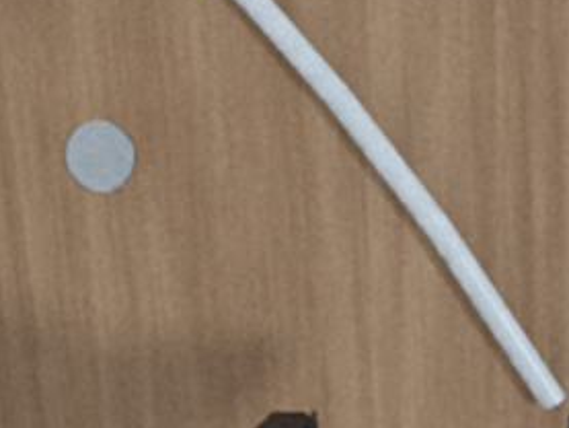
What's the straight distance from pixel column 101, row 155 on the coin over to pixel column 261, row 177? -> About 42 millimetres.
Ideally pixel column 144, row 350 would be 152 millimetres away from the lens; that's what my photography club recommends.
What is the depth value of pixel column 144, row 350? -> Its depth is about 220 millimetres.
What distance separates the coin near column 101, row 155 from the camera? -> I'd estimate 214 millimetres.
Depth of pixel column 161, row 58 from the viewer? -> It's 211 millimetres away.
